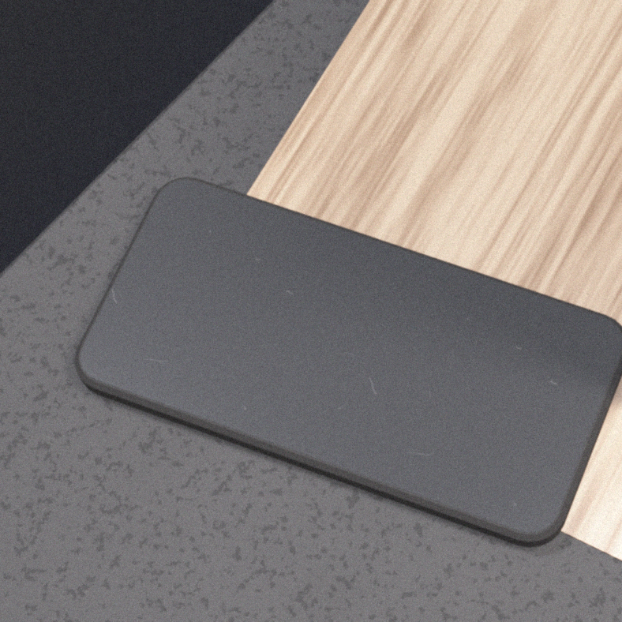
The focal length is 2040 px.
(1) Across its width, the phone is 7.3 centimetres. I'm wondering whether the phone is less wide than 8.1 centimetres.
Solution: Yes.
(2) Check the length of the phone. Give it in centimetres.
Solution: Around 15 centimetres.
